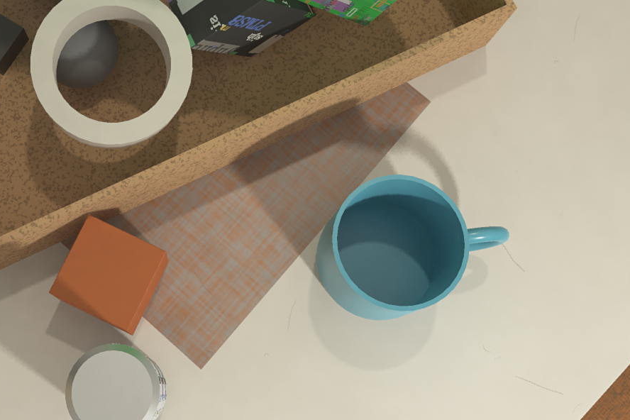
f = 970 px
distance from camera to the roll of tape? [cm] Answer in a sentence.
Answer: Relative to the camera, the roll of tape sits at a depth of 63.7 centimetres.
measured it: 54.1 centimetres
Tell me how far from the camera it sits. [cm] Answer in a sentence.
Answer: Along the camera's viewing axis, the roll of tape is 54.1 centimetres out.
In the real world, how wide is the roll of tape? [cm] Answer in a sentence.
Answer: The physical width of the roll of tape comes out to 8.7 centimetres.
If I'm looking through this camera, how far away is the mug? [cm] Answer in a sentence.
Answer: The distance between the lens and the mug is 58.7 centimetres.
